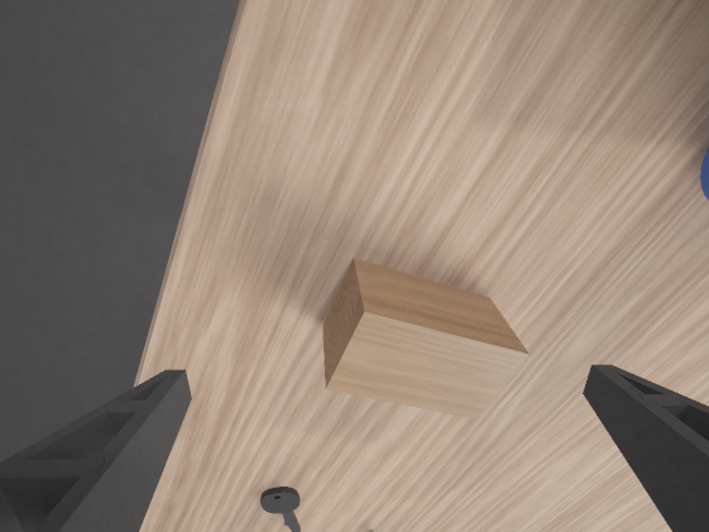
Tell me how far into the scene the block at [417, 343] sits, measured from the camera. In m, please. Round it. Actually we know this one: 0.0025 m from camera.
That 0.0025 m doesn't fit this picture. I'd estimate 0.14 m.

